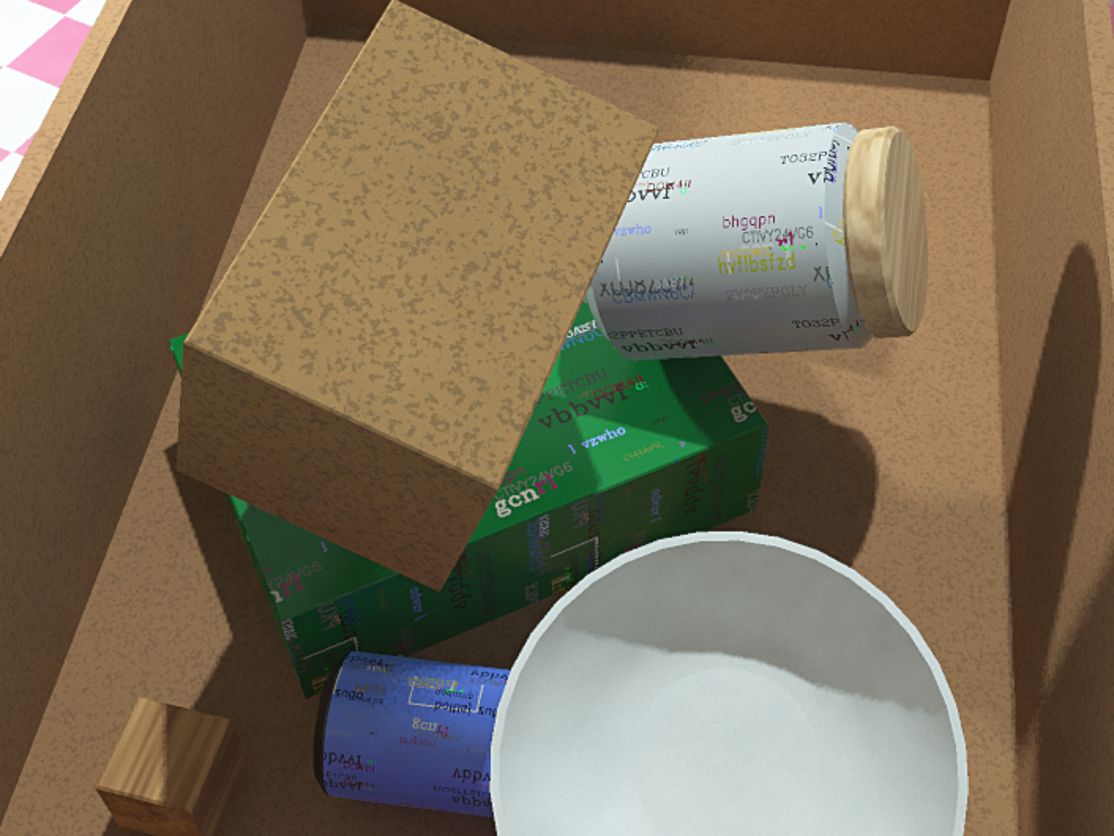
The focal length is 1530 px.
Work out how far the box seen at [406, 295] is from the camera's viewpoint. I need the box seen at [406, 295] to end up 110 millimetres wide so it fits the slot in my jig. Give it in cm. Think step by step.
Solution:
Actual size ≈ 9.6 cm
Endpoints: (257, 221), (555, 363)
Size in the image = √((555 − 257)² + (363 − 221)²) = 330 px
Distance = focal length × actual size ÷ size in the image = 1530 × 9.6 ÷ 330 = 44.5 cm
